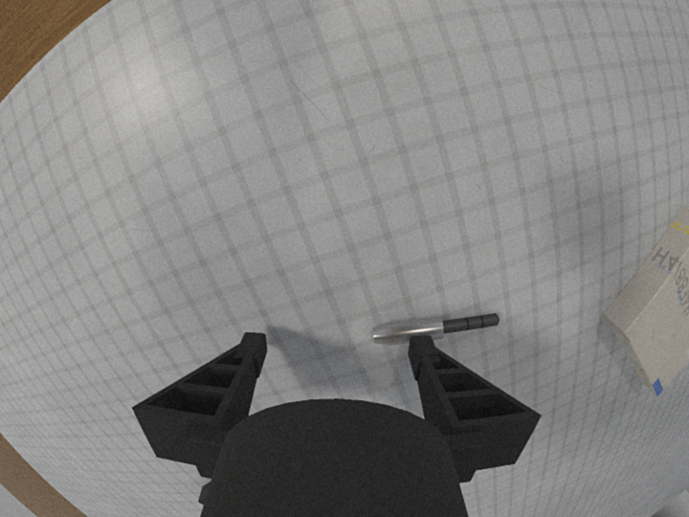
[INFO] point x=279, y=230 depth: 140 mm
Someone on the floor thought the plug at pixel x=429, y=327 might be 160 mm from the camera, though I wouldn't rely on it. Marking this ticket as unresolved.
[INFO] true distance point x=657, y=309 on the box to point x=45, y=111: 351 mm
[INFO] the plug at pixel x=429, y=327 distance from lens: 148 mm
